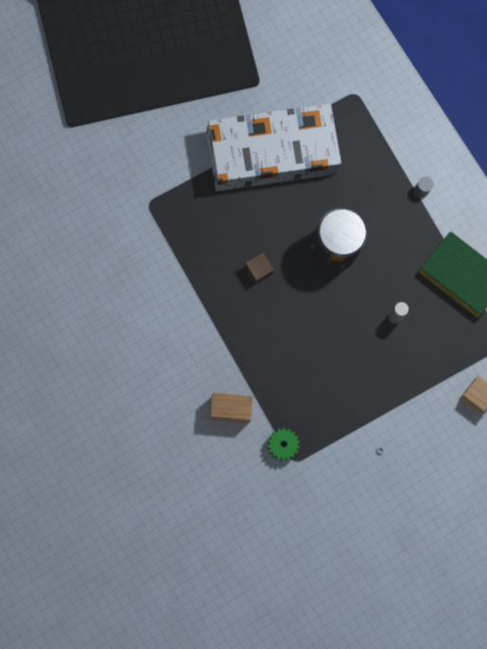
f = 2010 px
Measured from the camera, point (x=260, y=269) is 2.97 m away.
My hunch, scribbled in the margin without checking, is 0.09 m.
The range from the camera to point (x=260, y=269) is 2.97 m.
